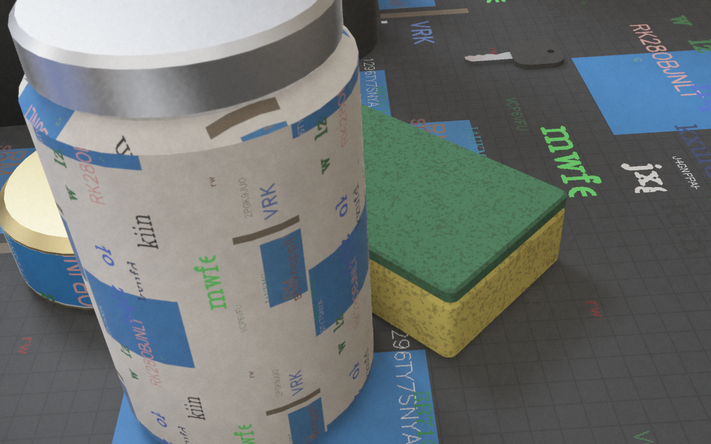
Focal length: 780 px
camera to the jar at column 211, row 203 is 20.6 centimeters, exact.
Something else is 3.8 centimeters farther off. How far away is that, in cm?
24.4 centimeters
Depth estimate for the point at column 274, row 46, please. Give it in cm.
around 19.3 centimeters
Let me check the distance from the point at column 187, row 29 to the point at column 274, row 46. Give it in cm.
around 2.2 centimeters
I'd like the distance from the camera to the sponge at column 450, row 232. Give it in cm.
around 31.9 centimeters
